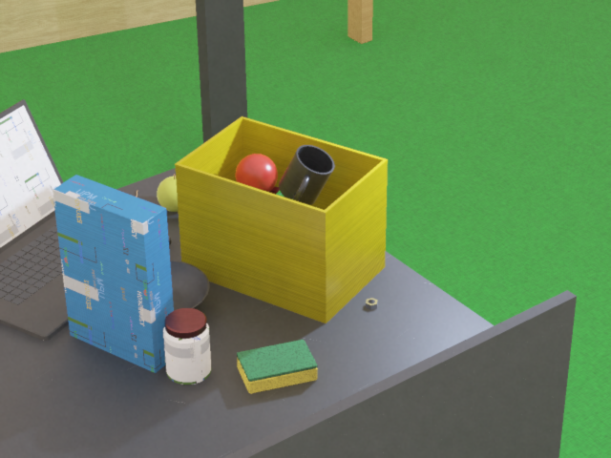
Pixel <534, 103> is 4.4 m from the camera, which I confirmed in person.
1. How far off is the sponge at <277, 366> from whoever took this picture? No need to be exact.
2.3 m.
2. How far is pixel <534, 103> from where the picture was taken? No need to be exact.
4.4 m.
